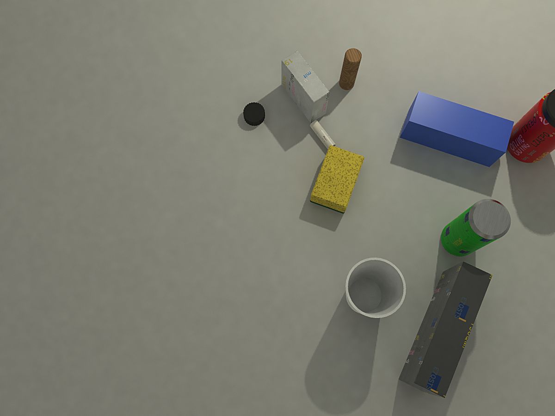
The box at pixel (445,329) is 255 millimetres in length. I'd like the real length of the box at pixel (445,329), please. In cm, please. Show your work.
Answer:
Physical span ≈ 25.5 cm (from the question)
There's nothing to calculate: the length is 25.5 cm.
